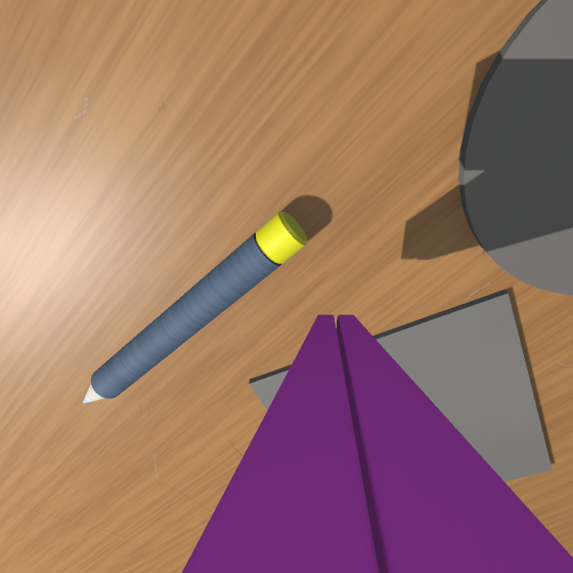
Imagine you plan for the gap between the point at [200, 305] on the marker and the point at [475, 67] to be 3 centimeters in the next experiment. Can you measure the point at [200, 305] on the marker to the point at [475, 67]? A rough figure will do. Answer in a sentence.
Measured in 3D, the distance from the point at [200, 305] on the marker to the point at [475, 67] is 9 centimeters.
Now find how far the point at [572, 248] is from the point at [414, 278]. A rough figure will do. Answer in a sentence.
Going straight from the point at [414, 278] to the point at [572, 248] covers 4 centimeters.
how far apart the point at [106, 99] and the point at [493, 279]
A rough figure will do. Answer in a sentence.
Measured in 3D, the distance from the point at [106, 99] to the point at [493, 279] is 12 centimeters.
